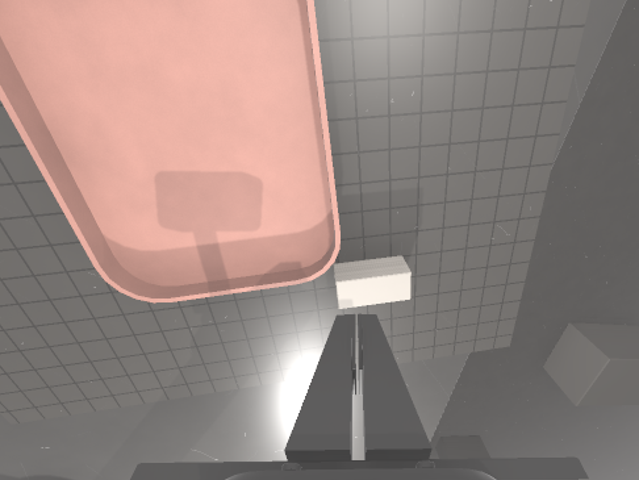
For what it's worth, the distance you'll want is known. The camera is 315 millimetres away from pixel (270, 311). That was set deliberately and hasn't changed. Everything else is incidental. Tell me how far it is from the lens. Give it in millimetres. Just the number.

315

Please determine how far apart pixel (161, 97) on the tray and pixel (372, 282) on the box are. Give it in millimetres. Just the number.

207

